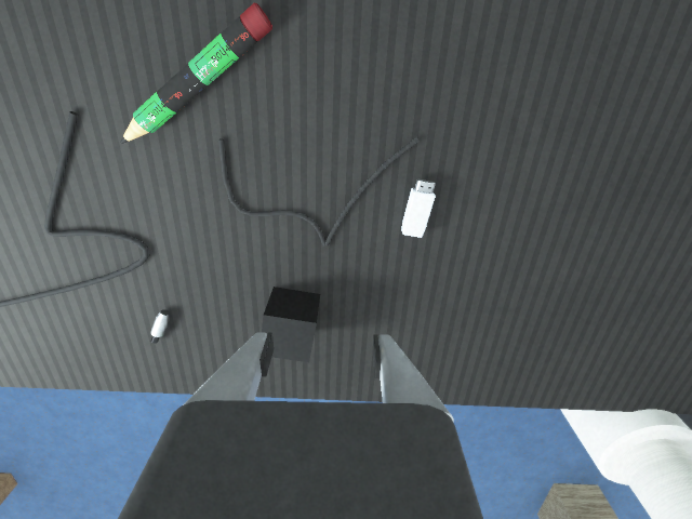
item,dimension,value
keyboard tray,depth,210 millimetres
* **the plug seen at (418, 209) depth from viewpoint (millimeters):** 235
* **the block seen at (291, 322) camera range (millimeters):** 246
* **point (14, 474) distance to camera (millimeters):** 1852
